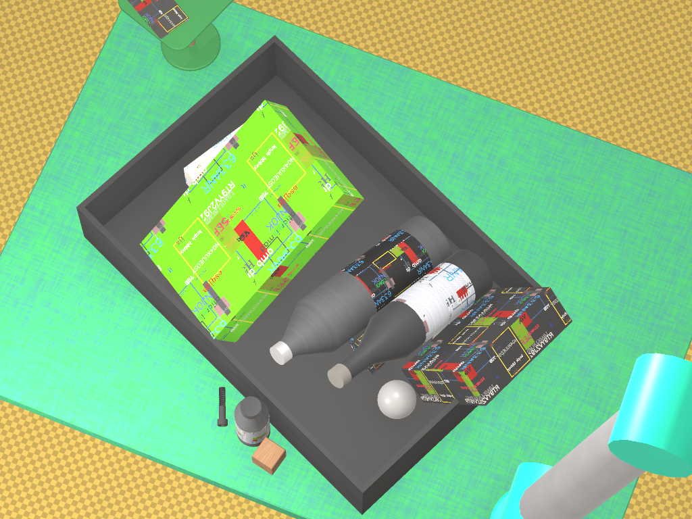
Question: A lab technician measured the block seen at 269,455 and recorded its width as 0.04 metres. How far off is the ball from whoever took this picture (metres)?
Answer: 3.69 metres

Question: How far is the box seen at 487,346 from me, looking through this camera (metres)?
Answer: 3.58 metres

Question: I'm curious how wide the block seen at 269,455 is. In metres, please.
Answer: 0.04 metres

